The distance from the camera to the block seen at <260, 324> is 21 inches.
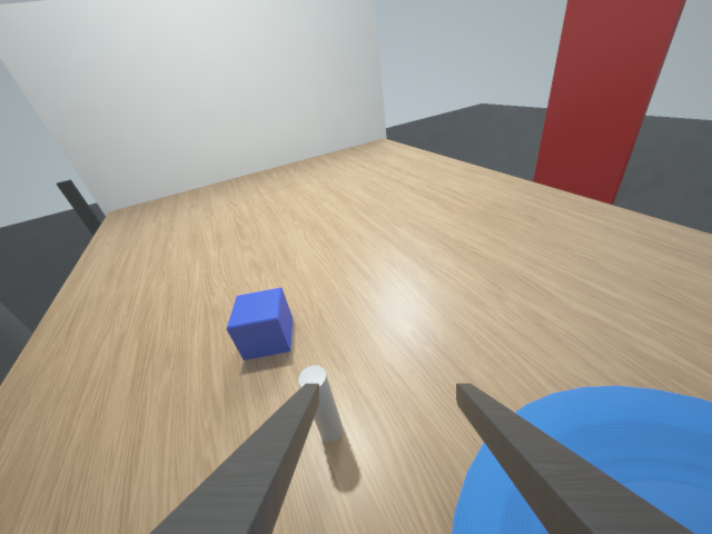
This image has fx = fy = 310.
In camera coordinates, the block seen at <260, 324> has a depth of 21 inches.
